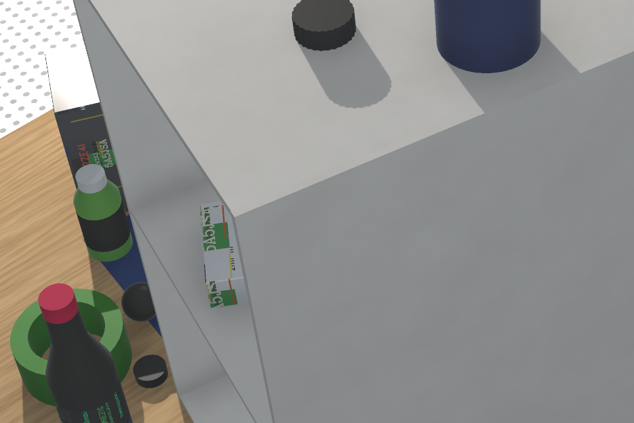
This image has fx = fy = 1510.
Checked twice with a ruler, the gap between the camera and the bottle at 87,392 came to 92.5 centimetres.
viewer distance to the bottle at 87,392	92.5 centimetres
